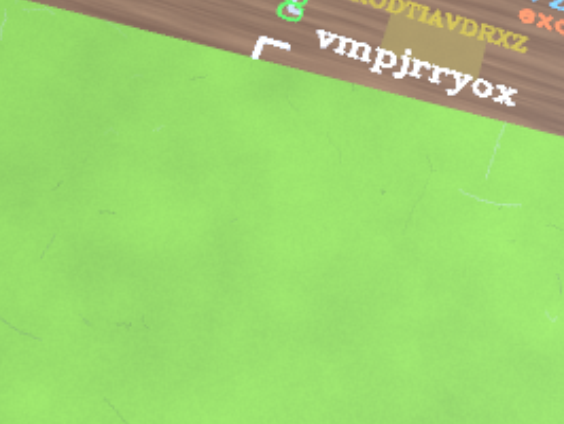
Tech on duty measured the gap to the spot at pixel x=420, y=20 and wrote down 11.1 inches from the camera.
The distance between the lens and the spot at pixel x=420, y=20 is 11.1 inches.
